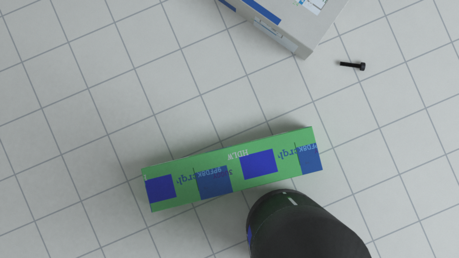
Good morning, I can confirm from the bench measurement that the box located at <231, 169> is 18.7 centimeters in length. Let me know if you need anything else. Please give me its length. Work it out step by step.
Physical size = 18.7 cm (your figure)
There's nothing to calculate: the length is 18.7 cm.
